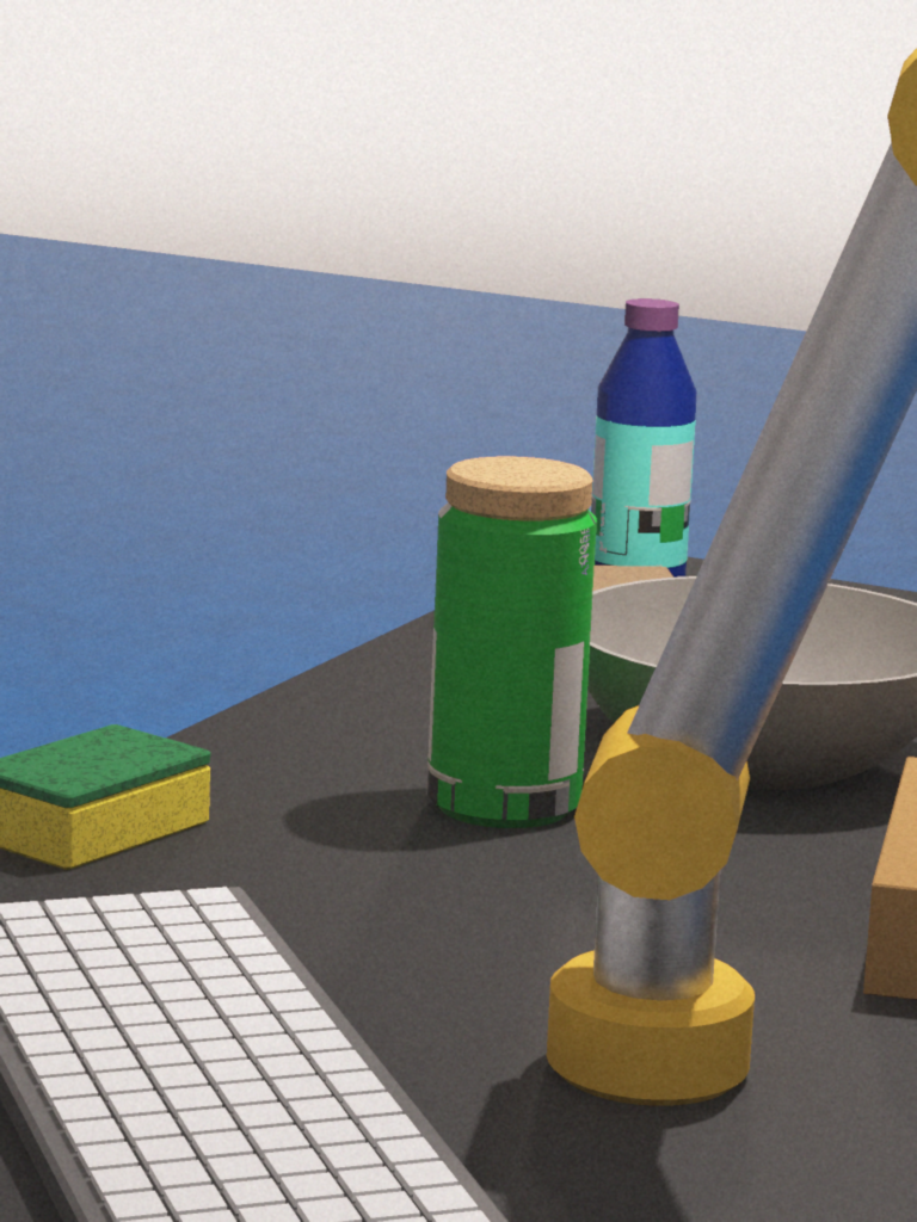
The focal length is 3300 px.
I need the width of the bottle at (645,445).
approximately 5.5 centimeters
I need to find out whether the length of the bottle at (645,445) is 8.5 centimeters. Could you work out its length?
approximately 14.9 centimeters
